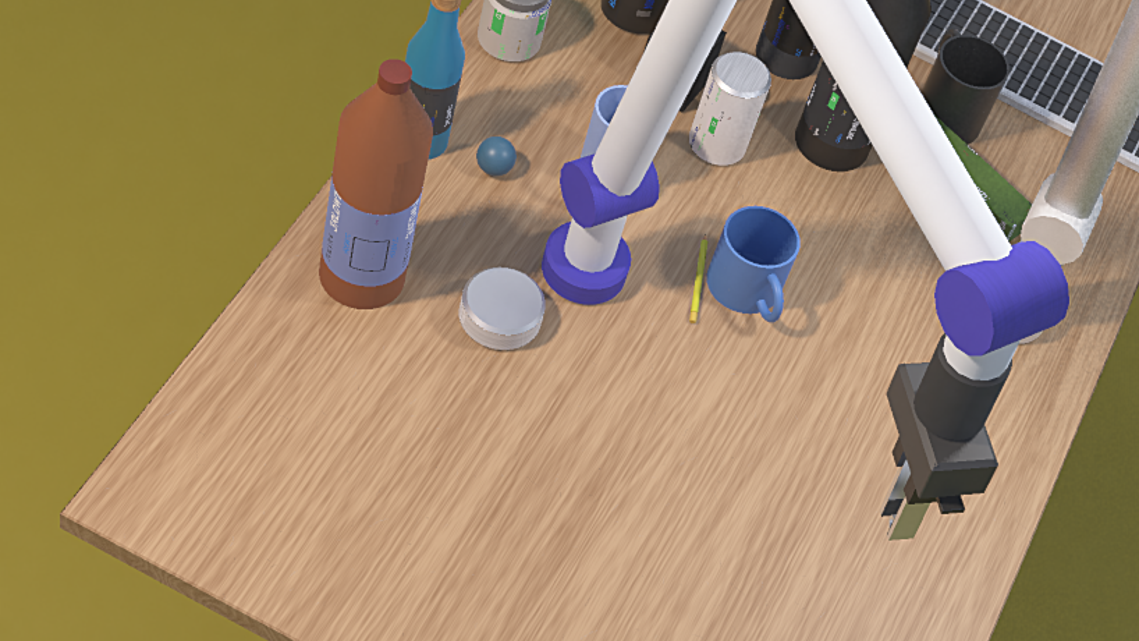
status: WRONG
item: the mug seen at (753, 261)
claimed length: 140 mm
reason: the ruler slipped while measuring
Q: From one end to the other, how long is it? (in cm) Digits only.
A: 11
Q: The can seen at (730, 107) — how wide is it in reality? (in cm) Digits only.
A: 6
